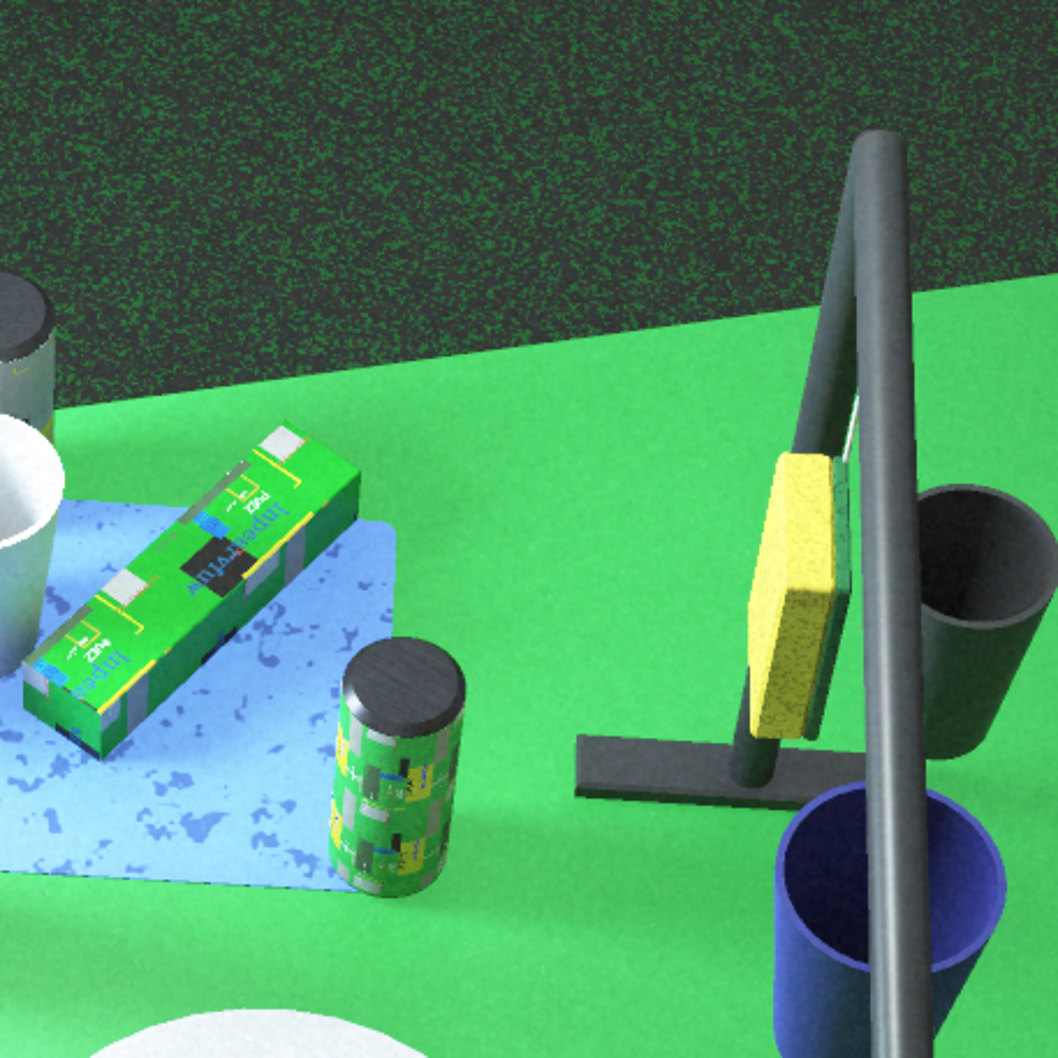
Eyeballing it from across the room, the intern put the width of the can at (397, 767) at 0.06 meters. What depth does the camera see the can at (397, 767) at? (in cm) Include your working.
True size ≈ 5.1 cm
Opposite edges: (337, 760), (454, 774)
Apparent size = sqrt((454 - 337)^2 + (774 - 760)^2) = 118 px
Focal length ≈ 4700 px
Distance from the camera = focal length * true size / apparent size = 4700 * 5.1 / 118 = 203.1 cm
